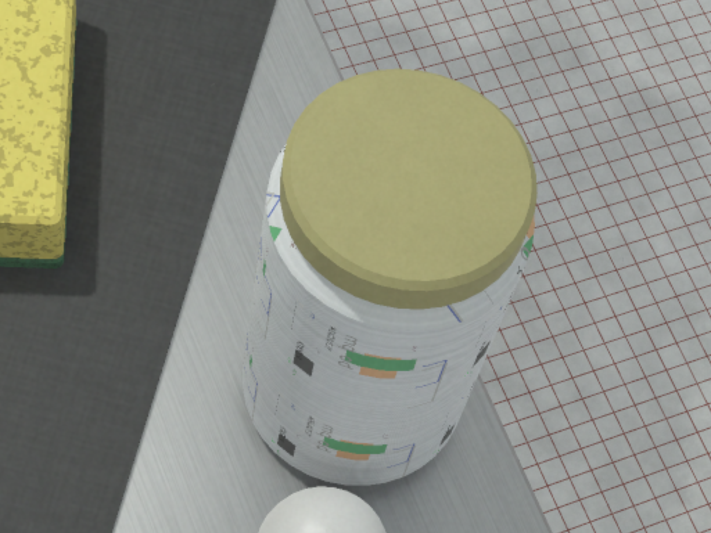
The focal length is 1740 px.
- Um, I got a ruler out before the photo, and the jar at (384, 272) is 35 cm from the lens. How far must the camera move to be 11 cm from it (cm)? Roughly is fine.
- 24 cm.
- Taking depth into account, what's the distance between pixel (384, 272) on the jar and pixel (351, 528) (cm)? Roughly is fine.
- ~8 cm.
